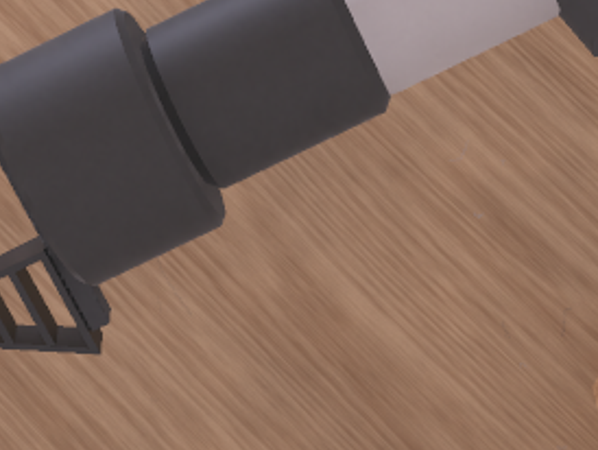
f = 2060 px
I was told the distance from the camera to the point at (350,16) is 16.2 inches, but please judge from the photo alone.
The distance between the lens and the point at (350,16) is 20.3 inches.
